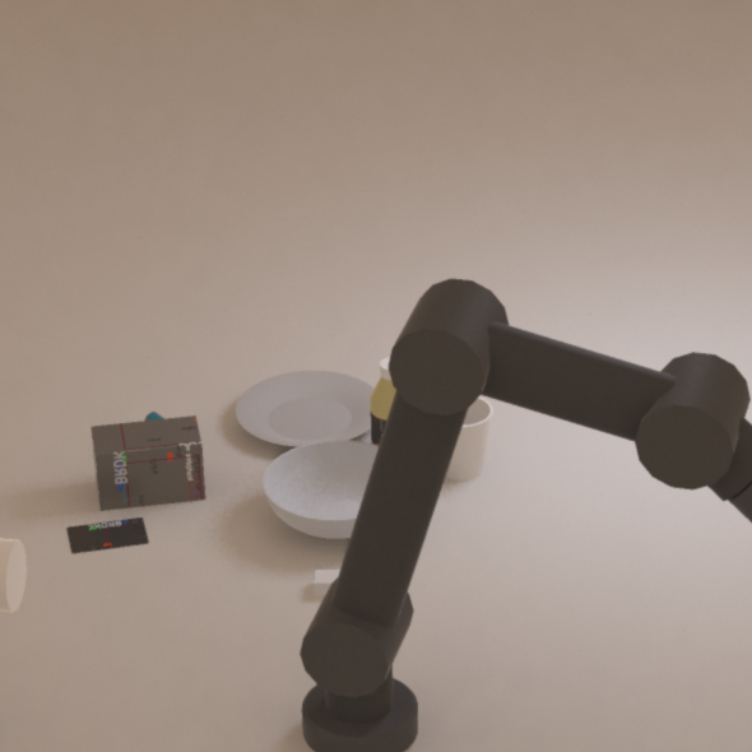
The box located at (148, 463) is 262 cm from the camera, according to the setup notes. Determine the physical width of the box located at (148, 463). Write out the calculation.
Depth = 262.0 cm (given)
Opposite edges: (94, 468), (202, 457)
Span in pixels = sqrt((202 - 94)**2 + (468 - 457)**2) = 109 px
Focal length ~ 2690 px
True span = depth * span in pixels / focal length = 262.0 * 109 / 2690 = 10.6 cm
